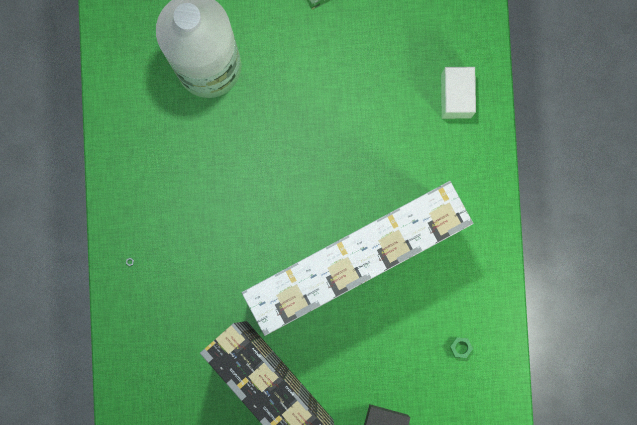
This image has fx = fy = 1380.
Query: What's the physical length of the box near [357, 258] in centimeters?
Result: 28 centimeters.
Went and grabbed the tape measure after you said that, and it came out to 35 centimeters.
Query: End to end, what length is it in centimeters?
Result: 35 centimeters.
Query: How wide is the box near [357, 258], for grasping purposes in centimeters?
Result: 7 centimeters.
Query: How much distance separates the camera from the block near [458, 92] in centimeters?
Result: 222 centimeters.
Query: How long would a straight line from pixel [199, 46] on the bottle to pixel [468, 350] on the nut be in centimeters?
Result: 68 centimeters.
